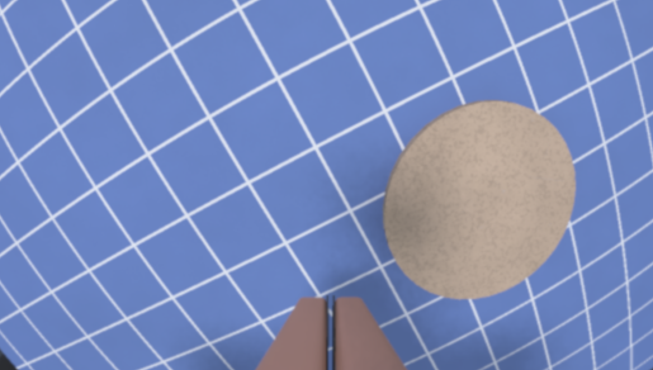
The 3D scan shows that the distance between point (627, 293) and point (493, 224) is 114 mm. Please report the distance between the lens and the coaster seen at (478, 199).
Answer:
168 mm.
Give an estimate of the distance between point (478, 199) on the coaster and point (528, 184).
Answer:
I get 24 mm.
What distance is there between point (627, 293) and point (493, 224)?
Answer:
114 mm, going by the figure you gave.
